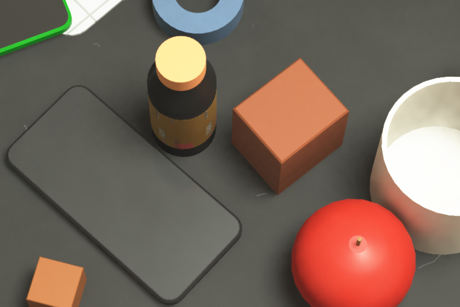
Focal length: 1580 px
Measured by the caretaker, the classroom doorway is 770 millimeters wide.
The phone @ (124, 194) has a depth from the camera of 1013 millimeters.
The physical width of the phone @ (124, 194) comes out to 73 millimeters.
